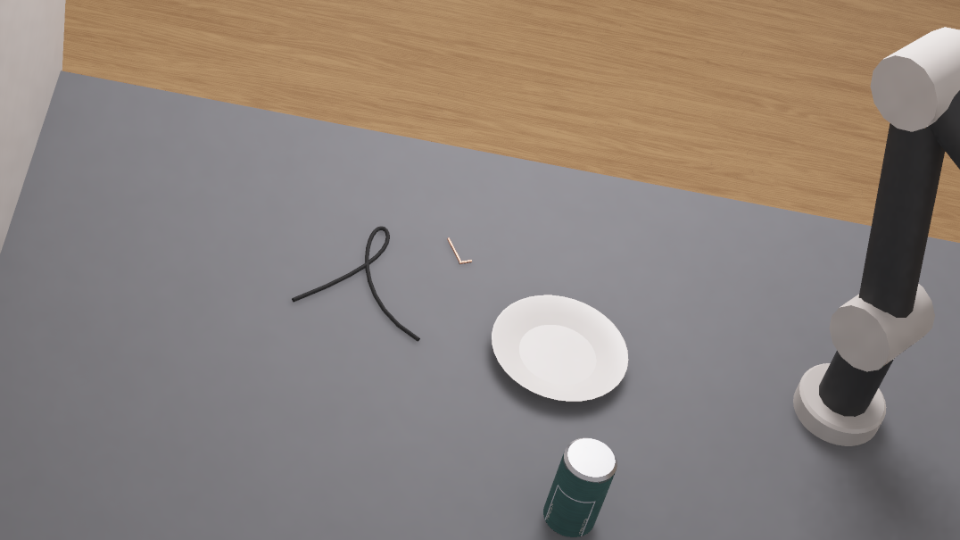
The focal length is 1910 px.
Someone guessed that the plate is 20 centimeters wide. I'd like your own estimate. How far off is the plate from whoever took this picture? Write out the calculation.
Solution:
Real size: about 18.4 cm
Opposite edges: (495, 322), (624, 373)
Size in the image = sqrt((624 - 495)^2 + (373 - 322)^2) = 139 px
Depth = focal length * real size / size in the image = 1910 * 18.4 / 139 = 252.8 cm
